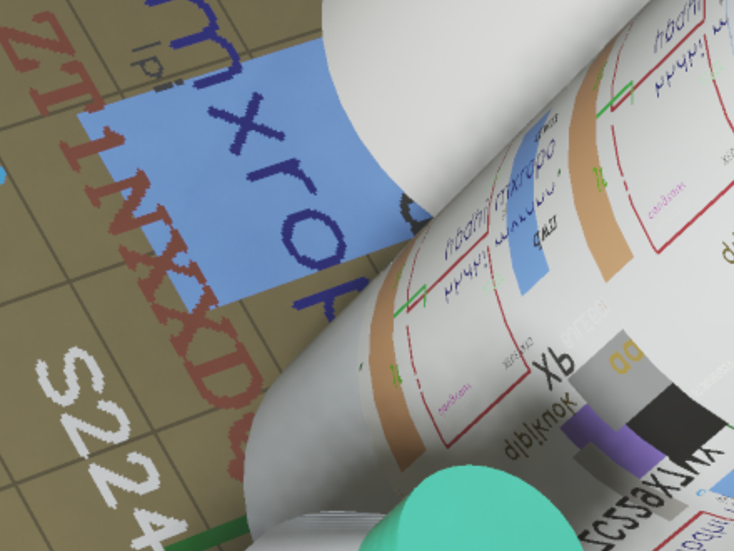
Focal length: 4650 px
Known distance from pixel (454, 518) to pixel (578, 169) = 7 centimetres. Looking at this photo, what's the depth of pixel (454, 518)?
62 centimetres
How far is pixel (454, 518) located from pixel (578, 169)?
7 centimetres
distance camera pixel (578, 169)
67 centimetres
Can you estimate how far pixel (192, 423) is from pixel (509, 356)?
8 centimetres
